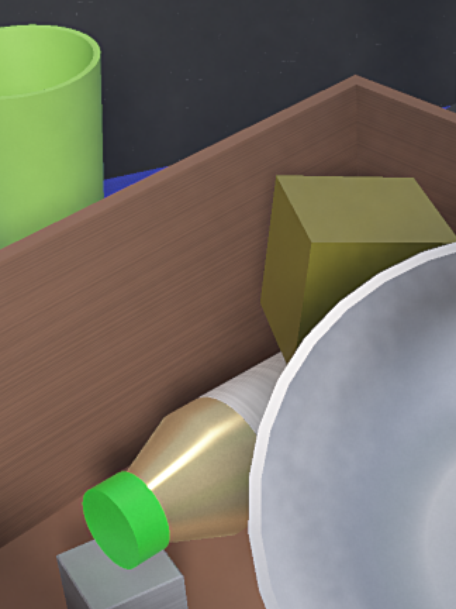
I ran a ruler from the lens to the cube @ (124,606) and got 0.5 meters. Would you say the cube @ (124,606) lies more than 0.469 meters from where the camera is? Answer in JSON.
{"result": true}
